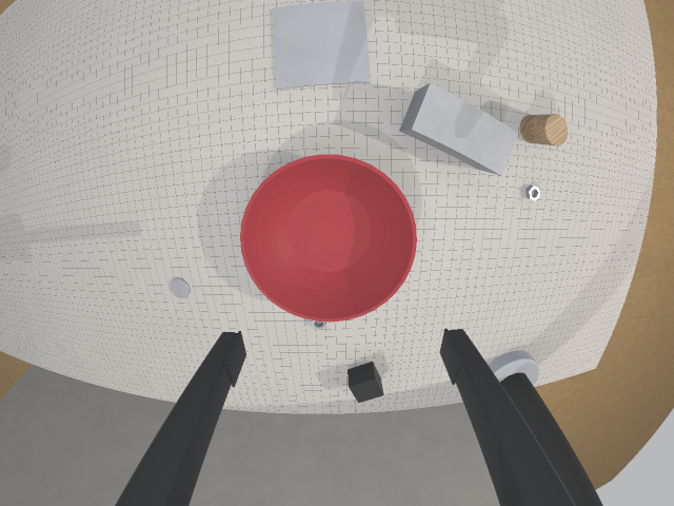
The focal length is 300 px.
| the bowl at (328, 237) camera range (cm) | 25 |
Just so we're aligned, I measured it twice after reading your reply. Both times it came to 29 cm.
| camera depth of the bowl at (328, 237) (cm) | 29 |
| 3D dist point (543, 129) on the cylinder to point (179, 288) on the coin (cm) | 41 |
